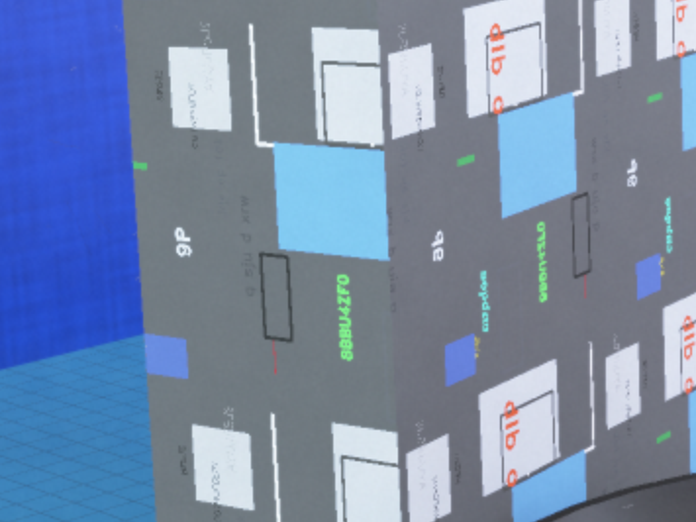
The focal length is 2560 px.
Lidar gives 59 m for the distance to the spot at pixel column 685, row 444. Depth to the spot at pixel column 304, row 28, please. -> 48.6 cm
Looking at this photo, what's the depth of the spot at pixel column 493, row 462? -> 52.4 cm
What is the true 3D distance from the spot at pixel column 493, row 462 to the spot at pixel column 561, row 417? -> 2.8 cm
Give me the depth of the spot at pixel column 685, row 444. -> It looks closer to 59.4 cm, so I'd double-check that 59 m.
